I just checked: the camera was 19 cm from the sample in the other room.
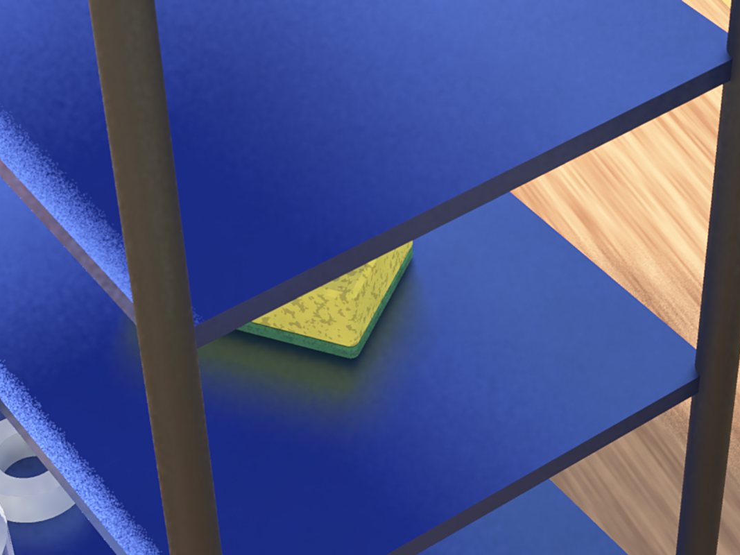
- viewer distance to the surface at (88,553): 105 cm
